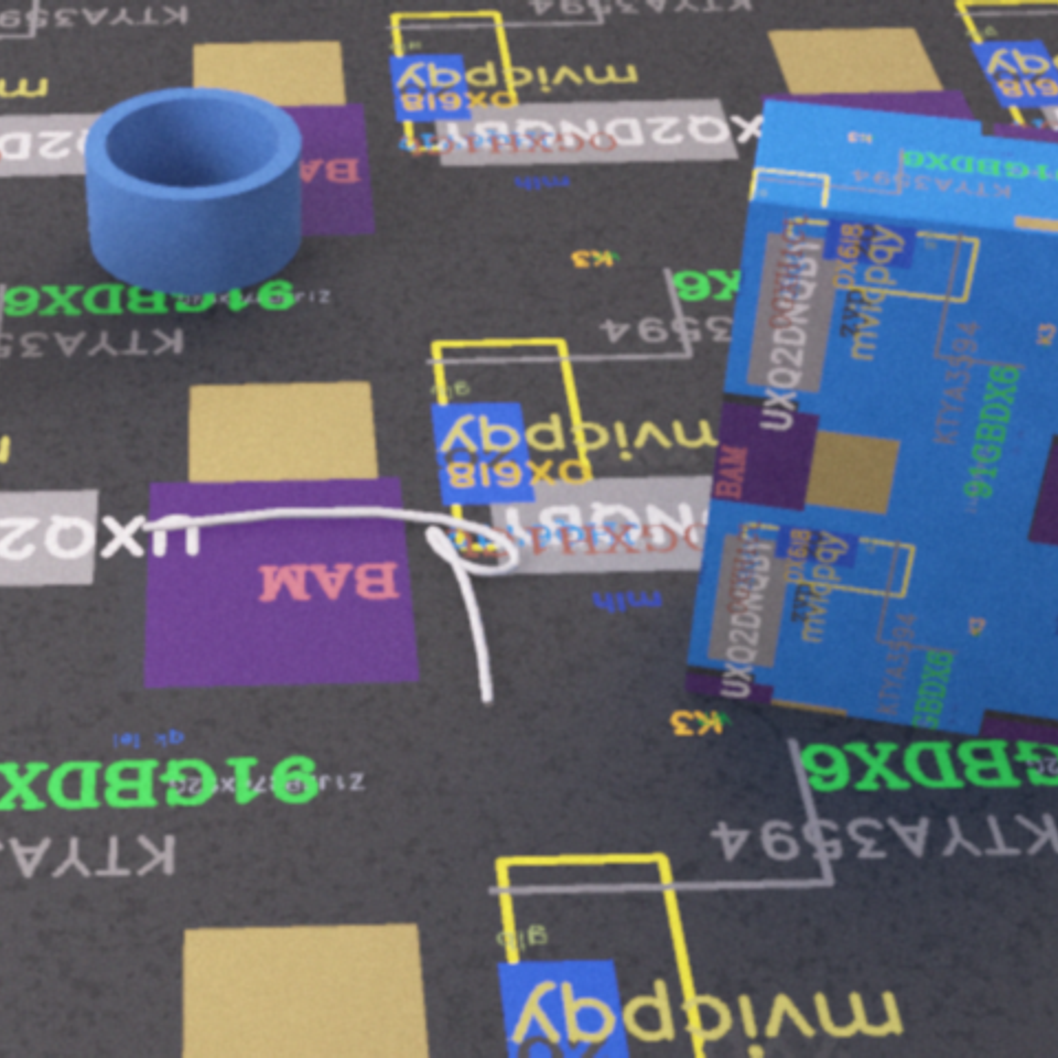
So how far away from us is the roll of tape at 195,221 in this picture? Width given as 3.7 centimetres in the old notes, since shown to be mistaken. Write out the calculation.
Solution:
Real size ≈ 9.2 cm
Edges: (87, 191), (300, 191)
Size in pixels = 300 - 87 = 213 px
Focal length ≈ 2370 px
Distance = focal length * real size / size in pixels = 2370 * 9.2 / 213 = 102.4 cm
